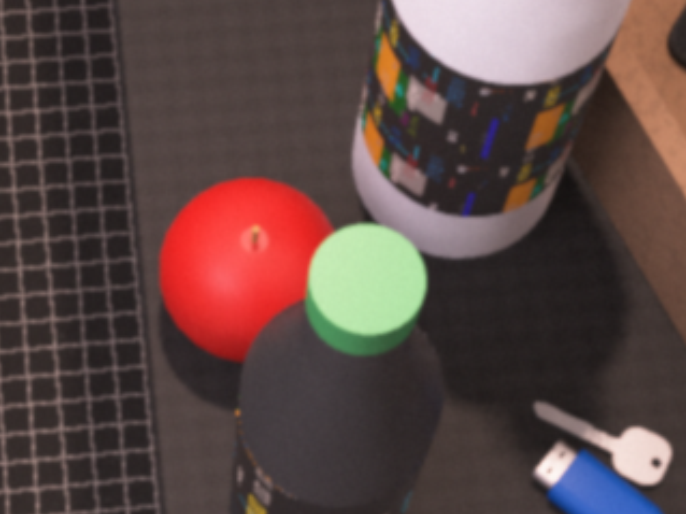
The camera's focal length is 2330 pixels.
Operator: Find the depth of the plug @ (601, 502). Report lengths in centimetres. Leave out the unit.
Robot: 80.7
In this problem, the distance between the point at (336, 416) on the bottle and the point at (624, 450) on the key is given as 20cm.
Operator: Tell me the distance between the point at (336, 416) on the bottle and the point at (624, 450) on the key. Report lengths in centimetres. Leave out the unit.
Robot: 20
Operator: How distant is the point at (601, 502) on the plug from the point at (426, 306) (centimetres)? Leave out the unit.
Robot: 9.4
